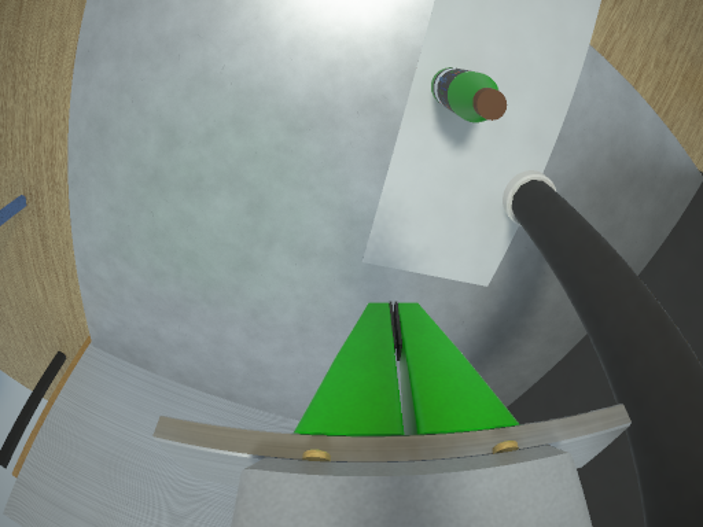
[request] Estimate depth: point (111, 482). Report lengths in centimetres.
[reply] 51.7
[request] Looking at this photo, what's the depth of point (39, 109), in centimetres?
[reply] 106.7
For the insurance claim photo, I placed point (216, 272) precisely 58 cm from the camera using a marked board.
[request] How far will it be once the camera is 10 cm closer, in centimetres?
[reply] 48
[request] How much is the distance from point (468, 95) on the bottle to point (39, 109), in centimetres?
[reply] 195.9
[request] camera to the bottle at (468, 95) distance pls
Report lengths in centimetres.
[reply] 28.4
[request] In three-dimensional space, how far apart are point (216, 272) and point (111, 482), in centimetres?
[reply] 56.4
